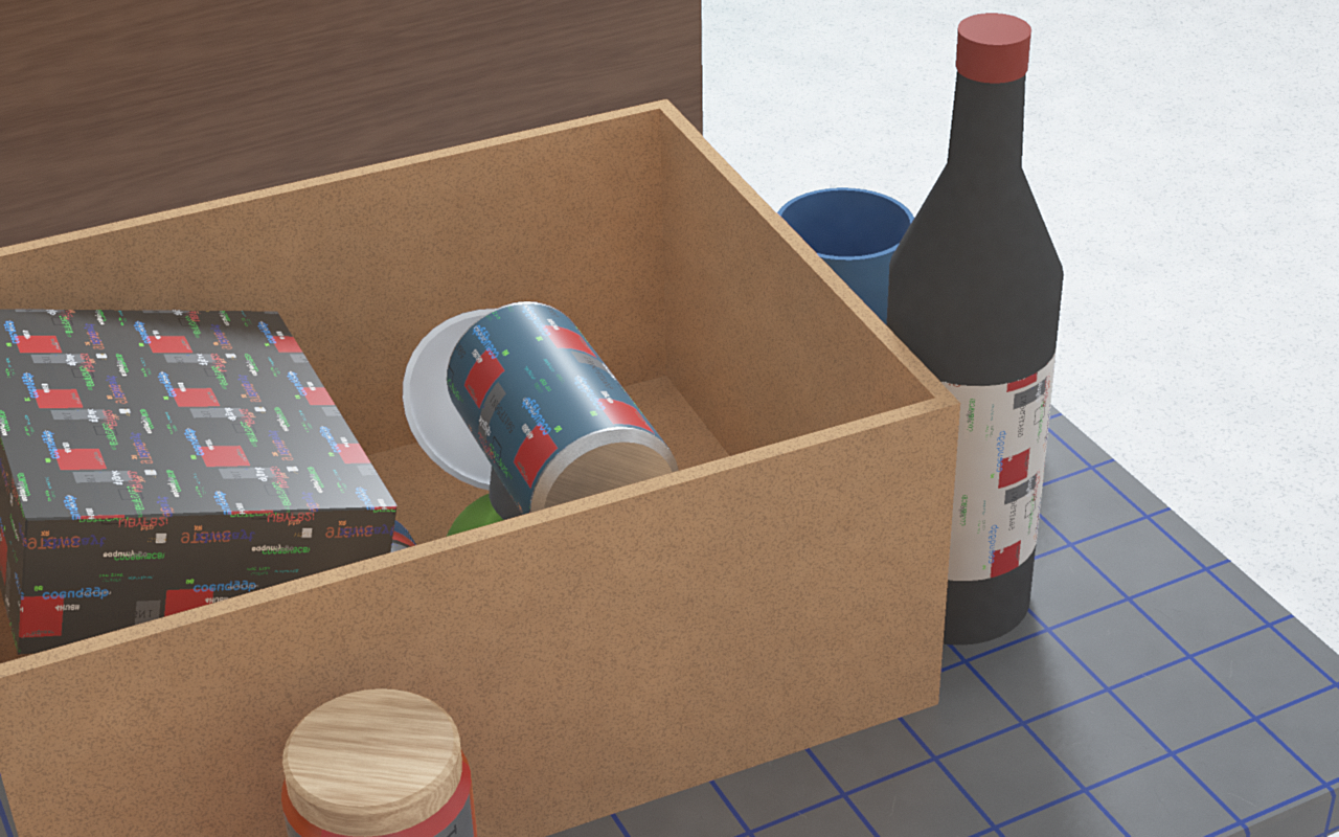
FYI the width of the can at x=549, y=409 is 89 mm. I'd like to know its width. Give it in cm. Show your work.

True size ≈ 8.9 cm (from the question)
Answer: 8.9 cm
